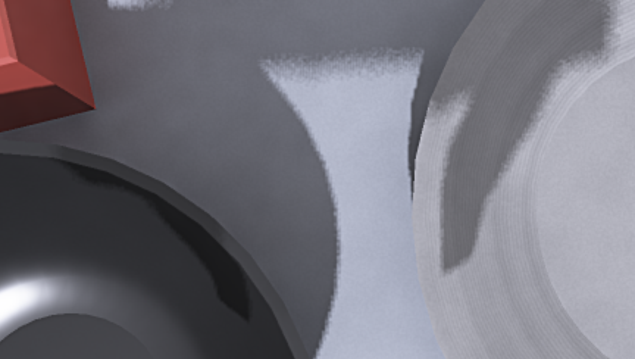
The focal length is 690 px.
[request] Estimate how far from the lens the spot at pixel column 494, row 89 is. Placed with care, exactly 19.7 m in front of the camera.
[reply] It looks closer to 19.7 cm, so I'd double-check that 19.7 m.
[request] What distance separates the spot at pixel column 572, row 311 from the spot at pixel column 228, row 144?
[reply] About 11.5 cm apart.
